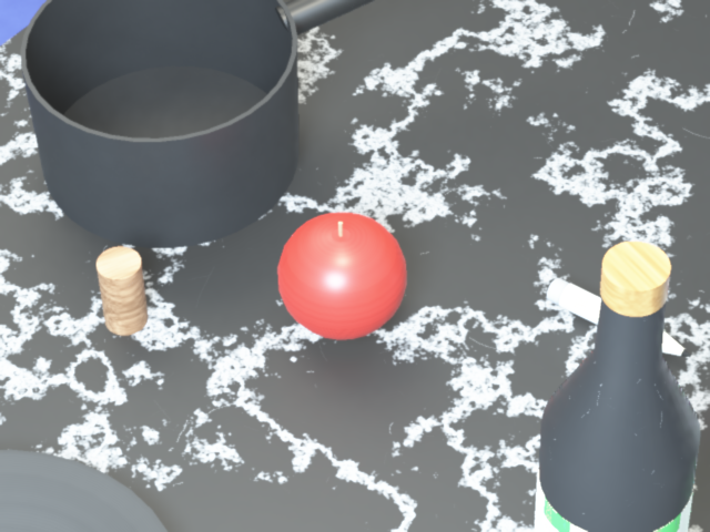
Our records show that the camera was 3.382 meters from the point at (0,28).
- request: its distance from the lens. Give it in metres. 3.382 meters
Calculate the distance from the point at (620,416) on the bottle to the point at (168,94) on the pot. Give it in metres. 0.632 meters
